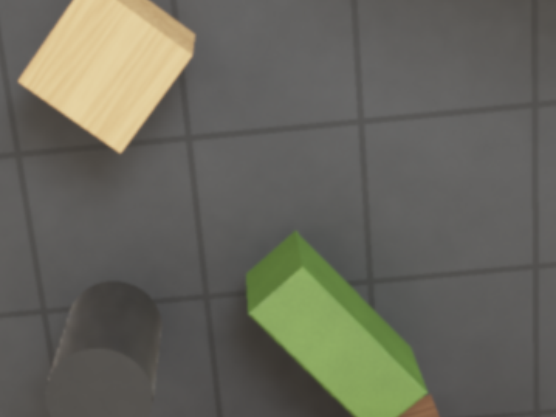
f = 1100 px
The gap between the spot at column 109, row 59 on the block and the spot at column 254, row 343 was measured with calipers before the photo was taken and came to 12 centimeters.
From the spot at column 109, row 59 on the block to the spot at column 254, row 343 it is 12 centimeters.
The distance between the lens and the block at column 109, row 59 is 31.2 centimeters.
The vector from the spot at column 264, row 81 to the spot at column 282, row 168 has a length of 3 centimeters.
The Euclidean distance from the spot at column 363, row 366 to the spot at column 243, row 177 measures 7.3 centimeters.
